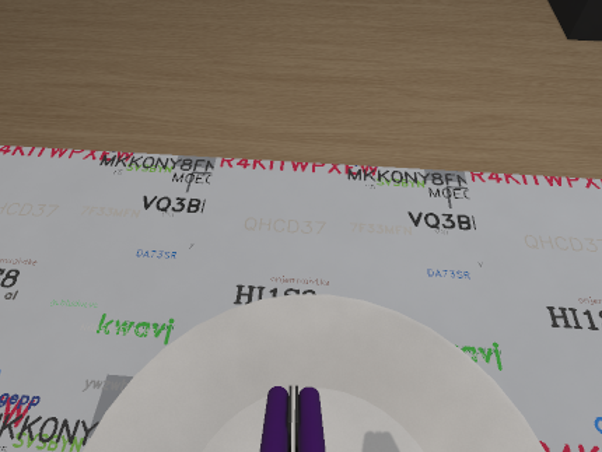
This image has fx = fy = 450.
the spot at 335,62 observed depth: 198.7 cm
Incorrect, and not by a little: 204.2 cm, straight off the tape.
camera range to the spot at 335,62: 204.2 cm
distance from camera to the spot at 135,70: 199.2 cm
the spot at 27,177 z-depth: 34.5 cm
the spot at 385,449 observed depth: 23.5 cm
